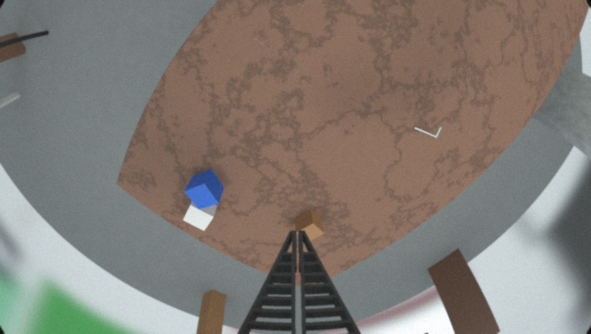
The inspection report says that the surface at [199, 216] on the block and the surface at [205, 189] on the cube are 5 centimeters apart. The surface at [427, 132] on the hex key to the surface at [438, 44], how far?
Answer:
9.2 centimeters
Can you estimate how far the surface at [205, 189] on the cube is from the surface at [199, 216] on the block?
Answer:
5 centimeters
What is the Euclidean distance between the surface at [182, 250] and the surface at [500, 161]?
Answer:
262.5 centimeters
